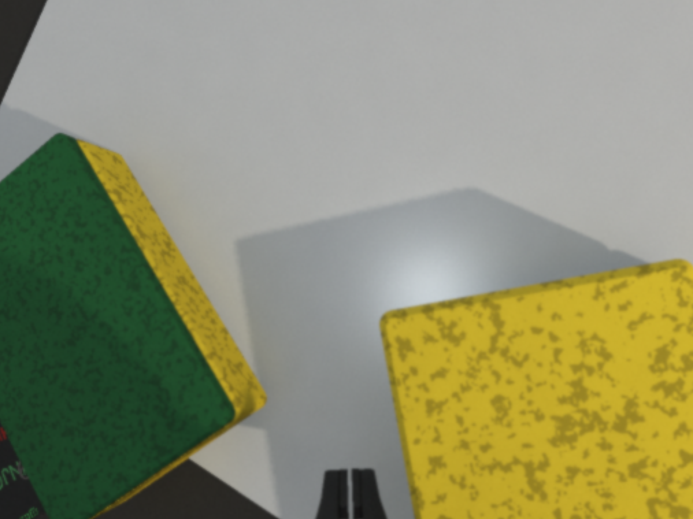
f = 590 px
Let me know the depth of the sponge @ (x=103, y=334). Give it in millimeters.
161 millimetres
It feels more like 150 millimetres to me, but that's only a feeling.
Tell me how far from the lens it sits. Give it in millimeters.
161 millimetres
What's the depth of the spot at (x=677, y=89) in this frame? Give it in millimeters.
155 millimetres
